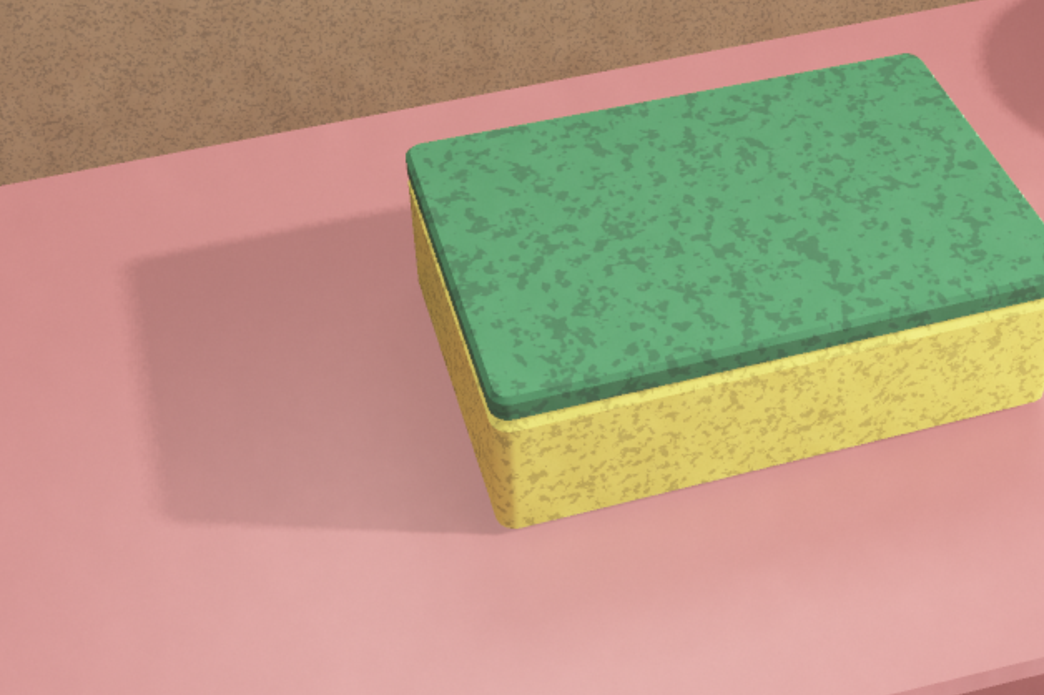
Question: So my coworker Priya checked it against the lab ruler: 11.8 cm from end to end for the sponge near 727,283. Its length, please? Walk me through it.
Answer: True size = 11.8 cm (as stated)
So the length is 11.8 cm.
